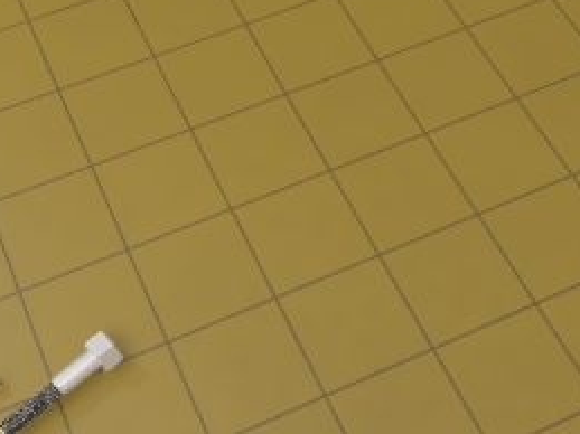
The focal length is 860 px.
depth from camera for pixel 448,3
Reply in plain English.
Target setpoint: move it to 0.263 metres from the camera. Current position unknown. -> Pixel 448,3 sits about 0.394 metres away.
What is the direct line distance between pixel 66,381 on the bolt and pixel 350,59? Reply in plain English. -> Somewhere around 0.182 metres.
